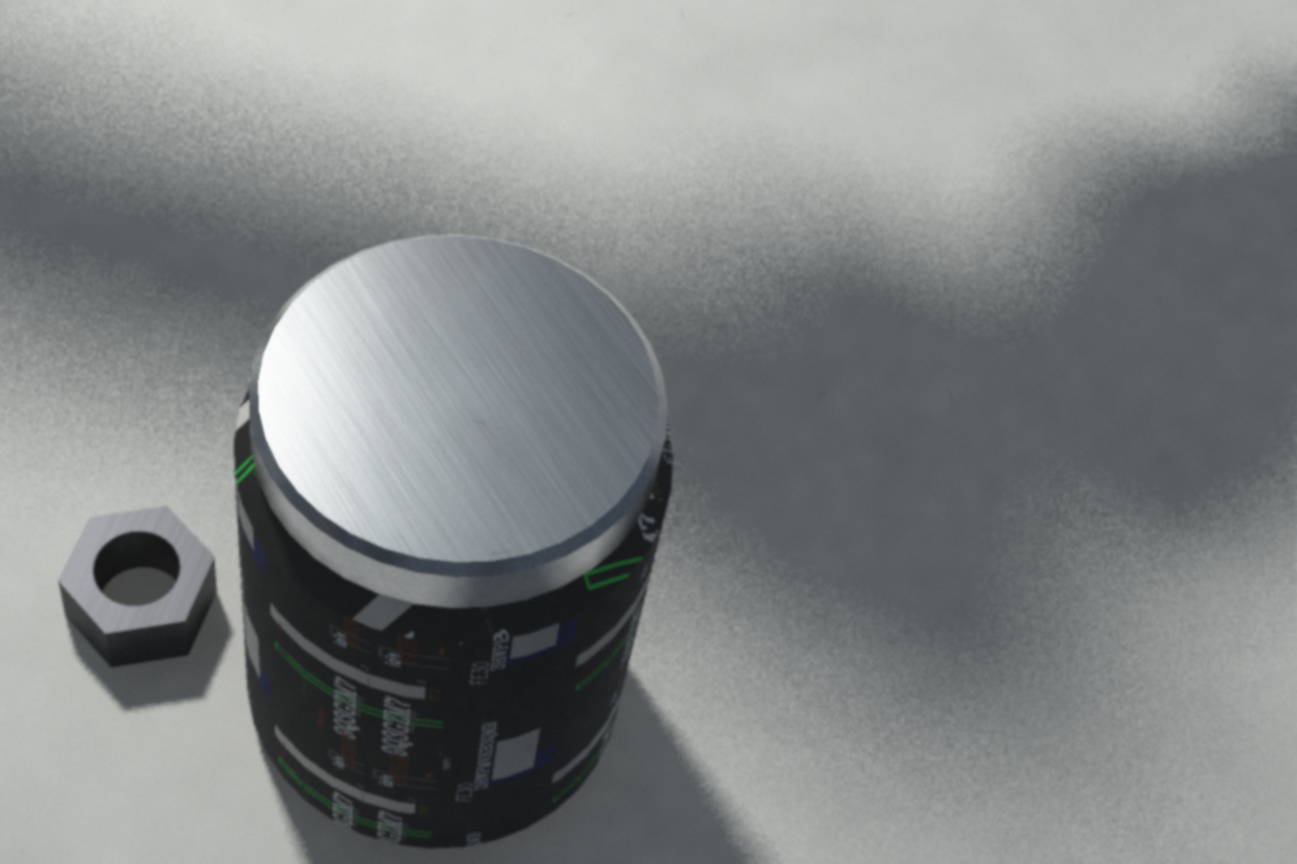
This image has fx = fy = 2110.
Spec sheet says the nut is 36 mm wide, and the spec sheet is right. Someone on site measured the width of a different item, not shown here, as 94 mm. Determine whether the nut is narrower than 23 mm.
no
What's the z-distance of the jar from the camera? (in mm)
384 mm
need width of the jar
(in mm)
83 mm
